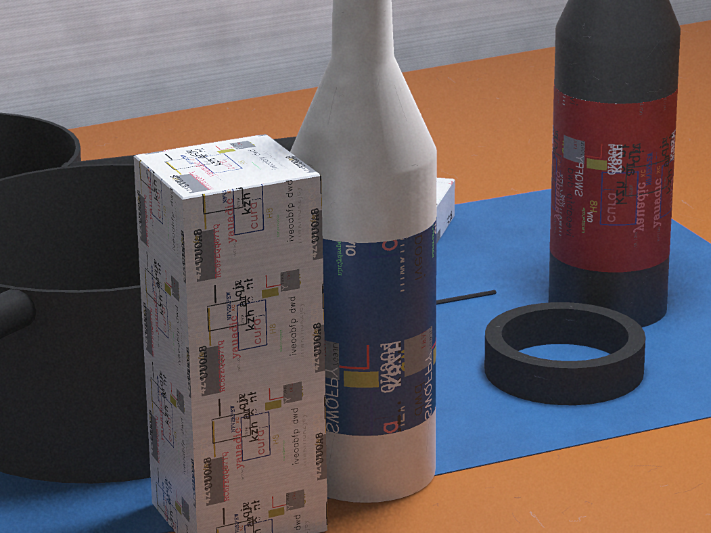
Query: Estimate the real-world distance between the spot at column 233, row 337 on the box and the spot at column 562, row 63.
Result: 35.2 cm.
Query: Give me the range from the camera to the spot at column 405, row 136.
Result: 108.7 cm.
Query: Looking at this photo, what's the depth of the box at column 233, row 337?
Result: 105.6 cm.
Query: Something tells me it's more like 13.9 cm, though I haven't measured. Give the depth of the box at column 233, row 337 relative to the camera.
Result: 105.6 cm.
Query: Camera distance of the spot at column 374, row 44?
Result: 107.7 cm.
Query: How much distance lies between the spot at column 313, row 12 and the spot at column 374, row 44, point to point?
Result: 81.3 cm.
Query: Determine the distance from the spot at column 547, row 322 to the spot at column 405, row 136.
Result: 27.8 cm.
